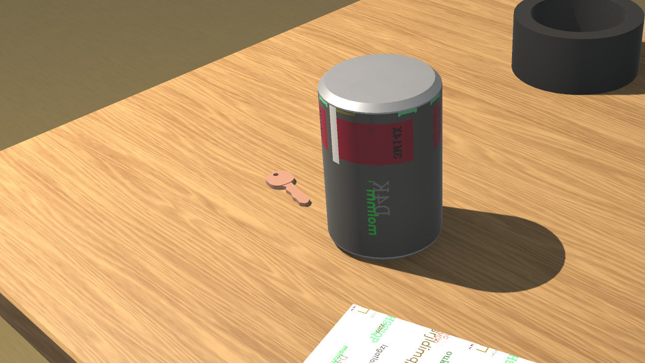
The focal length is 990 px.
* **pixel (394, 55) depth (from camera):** 61.1cm.
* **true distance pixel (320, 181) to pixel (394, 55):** 12.7cm.
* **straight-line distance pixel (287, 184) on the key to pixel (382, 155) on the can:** 13.7cm.
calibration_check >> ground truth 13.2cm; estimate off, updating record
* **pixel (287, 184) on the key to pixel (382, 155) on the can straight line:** 13.2cm.
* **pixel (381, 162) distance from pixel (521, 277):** 10.6cm.
